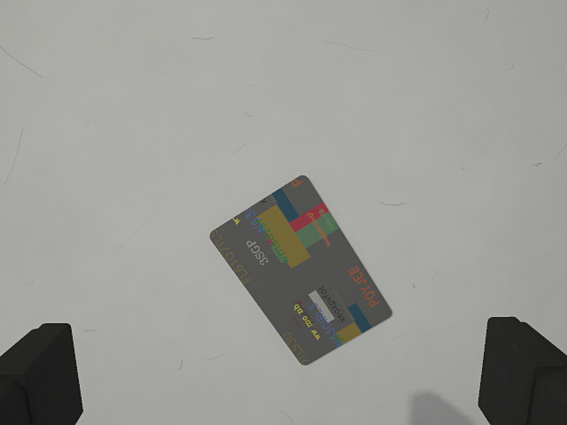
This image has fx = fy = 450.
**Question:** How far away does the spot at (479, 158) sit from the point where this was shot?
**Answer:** about 20.8 cm

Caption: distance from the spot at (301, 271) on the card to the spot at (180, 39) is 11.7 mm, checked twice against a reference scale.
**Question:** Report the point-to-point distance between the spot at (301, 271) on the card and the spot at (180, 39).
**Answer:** 11.7 mm can't be right. It looks like about 11.7 cm.

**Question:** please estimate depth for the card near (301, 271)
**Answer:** about 21.8 cm

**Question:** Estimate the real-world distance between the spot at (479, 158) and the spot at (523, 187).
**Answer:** about 2.7 cm

